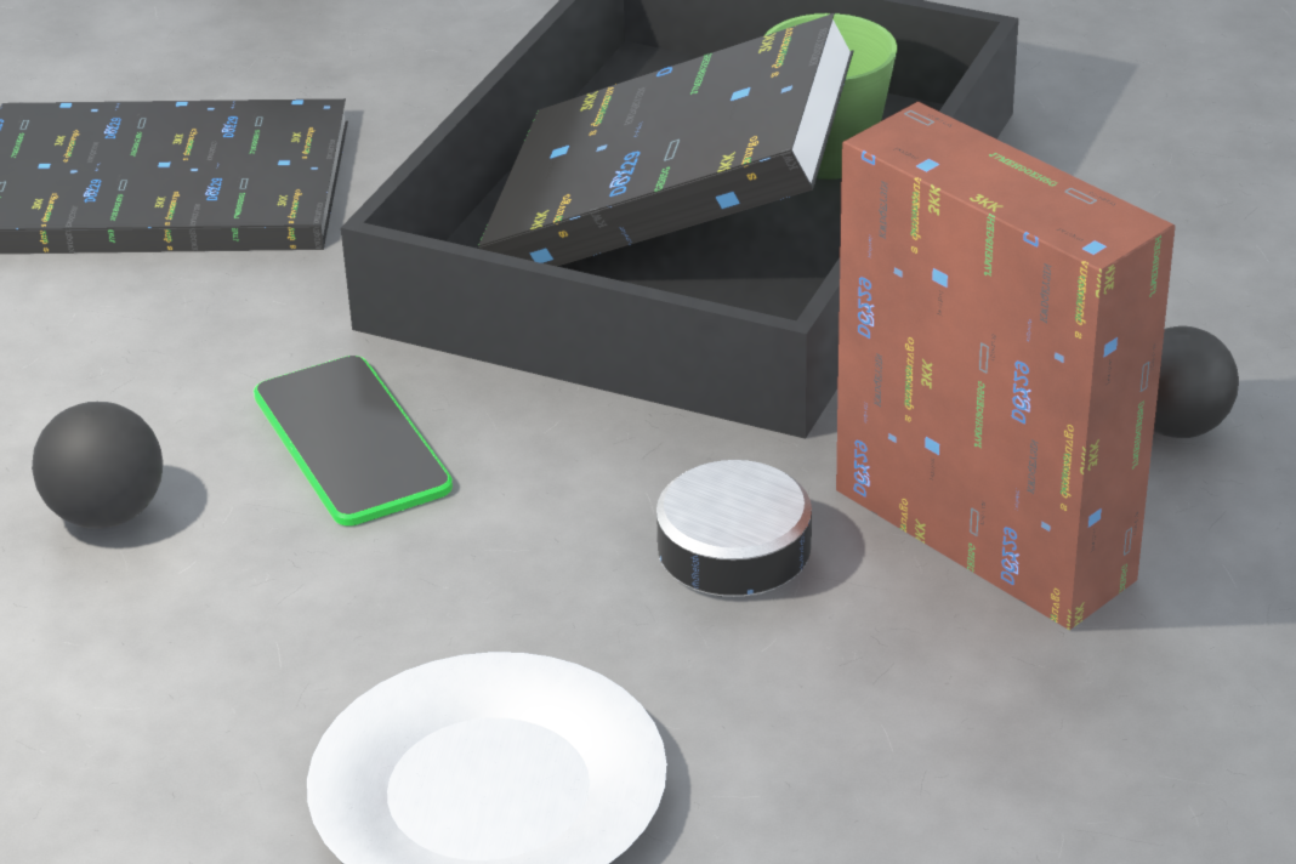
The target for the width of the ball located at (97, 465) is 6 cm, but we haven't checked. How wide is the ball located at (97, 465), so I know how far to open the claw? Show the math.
Distance ≈ 149.2 cm
Endpoints: (51, 510), (142, 419)
Span in pixels = √((142 - 51)² + (510 - 419)²) = 129 px
Focal length ≈ 2720 px
True span = distance × span in pixels / focal length = 149.2 × 129 / 2720 = 7.1 cm
